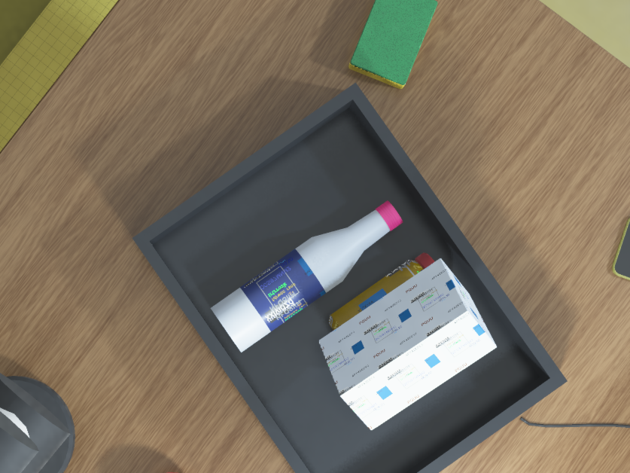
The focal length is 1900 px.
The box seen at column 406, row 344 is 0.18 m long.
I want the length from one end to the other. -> From what you told me, 0.18 m.
